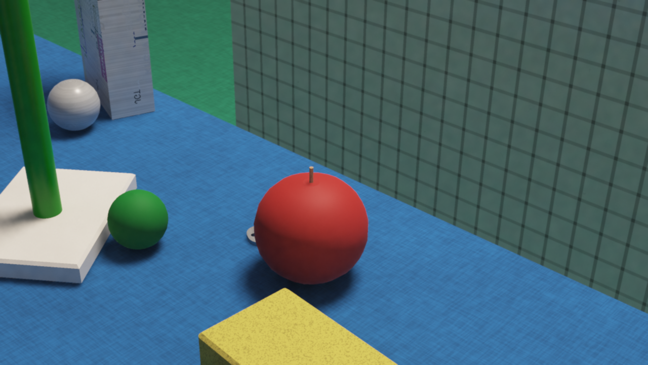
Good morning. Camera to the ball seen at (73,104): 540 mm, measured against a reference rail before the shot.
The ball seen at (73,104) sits 540 mm from the camera.
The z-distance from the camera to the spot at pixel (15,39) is 402 mm.
